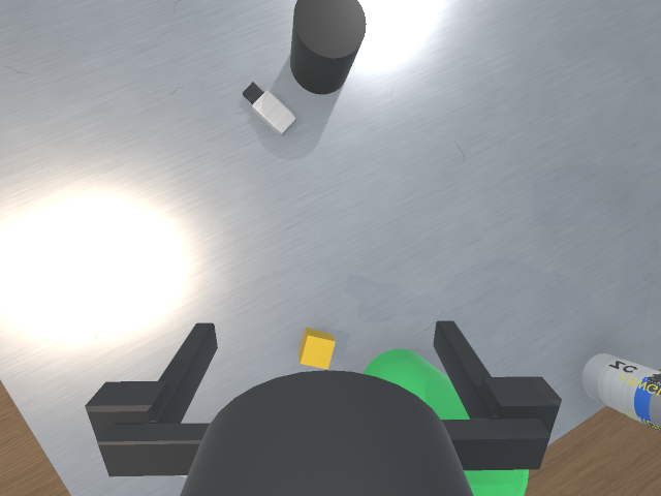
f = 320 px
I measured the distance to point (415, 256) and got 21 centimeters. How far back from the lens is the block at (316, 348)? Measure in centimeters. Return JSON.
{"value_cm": 18.3}
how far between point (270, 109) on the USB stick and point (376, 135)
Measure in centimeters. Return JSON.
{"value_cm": 6.8}
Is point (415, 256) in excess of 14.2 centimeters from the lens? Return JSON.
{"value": true}
